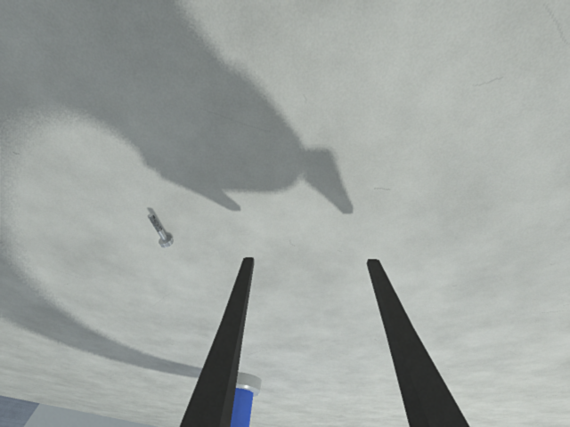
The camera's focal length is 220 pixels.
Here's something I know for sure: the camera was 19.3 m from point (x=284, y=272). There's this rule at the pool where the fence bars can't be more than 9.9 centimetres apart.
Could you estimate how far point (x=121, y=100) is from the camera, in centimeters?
10.8 centimetres
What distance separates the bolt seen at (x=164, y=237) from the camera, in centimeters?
16.3 centimetres
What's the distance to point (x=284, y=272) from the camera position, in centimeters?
About 19.3 centimetres, going by the photo. Is 19.3 m a typo?
